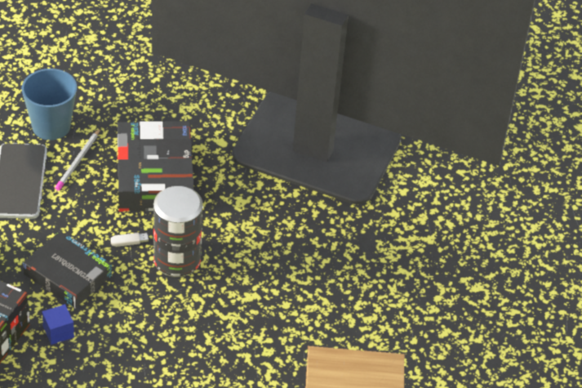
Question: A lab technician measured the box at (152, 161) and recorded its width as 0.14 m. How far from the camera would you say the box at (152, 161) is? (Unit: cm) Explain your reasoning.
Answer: True span = 14.0 cm, as given
Opposite edges: (118, 166), (192, 165)
Apparent span = √((192 − 118)² + (166 − 165)²) = 74 px
Focal length ≈ 1730 px
Depth = focal length × true span / apparent span = 1730 × 14.0 / 74 = 327.3 cm
